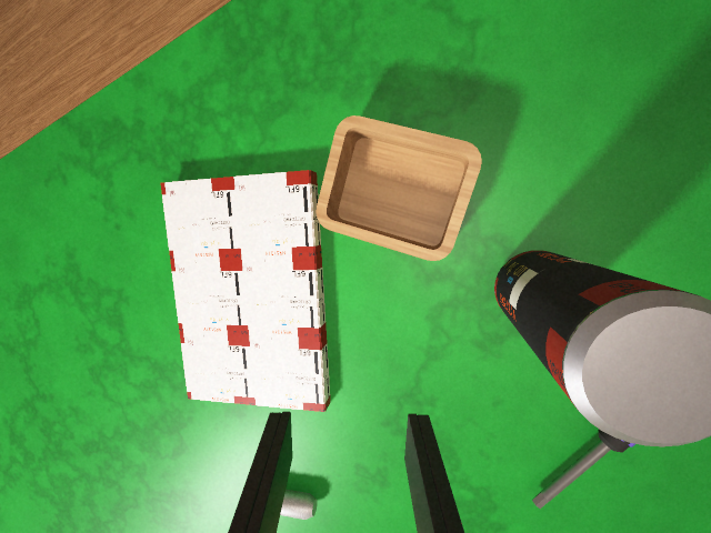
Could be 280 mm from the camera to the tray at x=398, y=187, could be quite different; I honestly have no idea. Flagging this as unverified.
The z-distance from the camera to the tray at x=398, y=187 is 237 mm.
